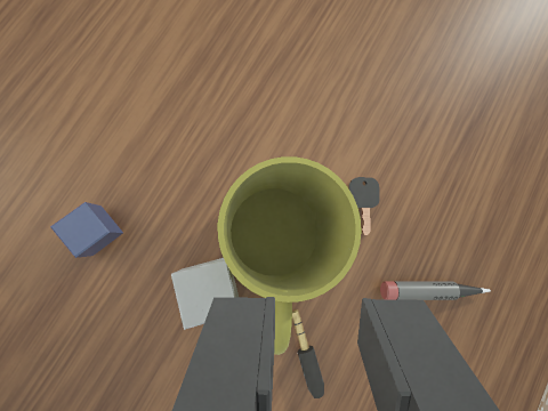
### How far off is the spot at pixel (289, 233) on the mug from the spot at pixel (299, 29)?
0.175 m

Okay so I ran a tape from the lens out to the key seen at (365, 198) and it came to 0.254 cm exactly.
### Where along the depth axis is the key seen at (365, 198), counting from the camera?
0.254 cm can't be right. It looks like about 0.254 m.

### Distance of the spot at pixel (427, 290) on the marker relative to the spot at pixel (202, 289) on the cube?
0.17 m

